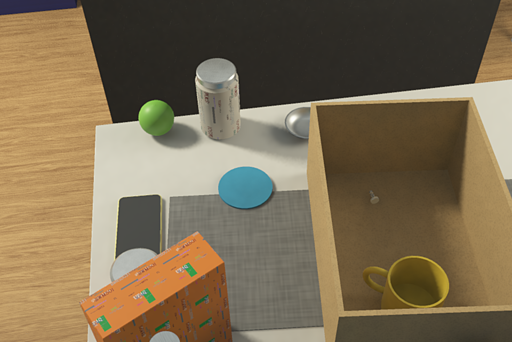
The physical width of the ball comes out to 65 millimeters.
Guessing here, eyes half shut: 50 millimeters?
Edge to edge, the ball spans 65 millimeters.
